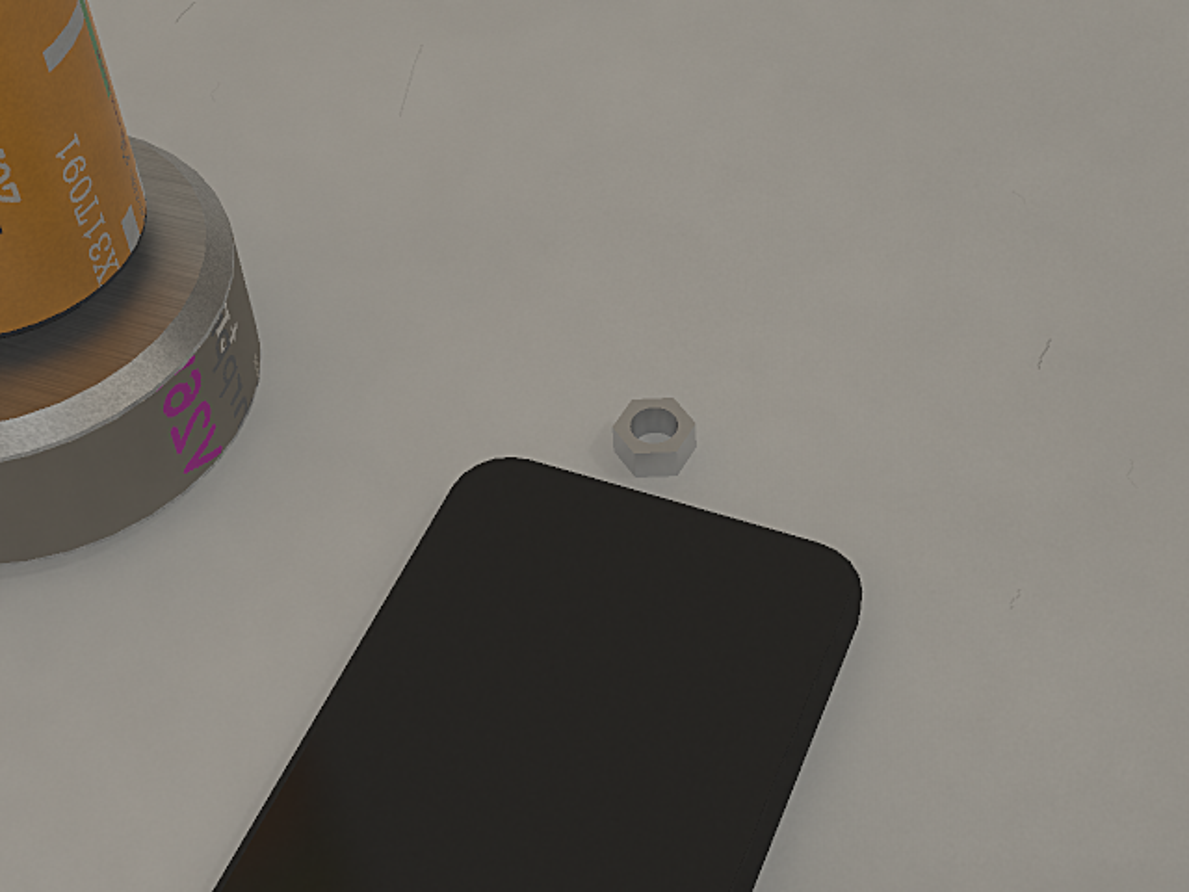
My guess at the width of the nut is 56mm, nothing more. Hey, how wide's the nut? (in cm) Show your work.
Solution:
Distance from the camera ≈ 33.7 cm
Endpoints: (614, 437), (695, 437)
Span in the image = 695 − 614 = 81 px
Focal length ≈ 1920 px
Real span = distance from the camera × span in the image ÷ focal length = 33.7 × 81 ÷ 1920 = 1.4 cm
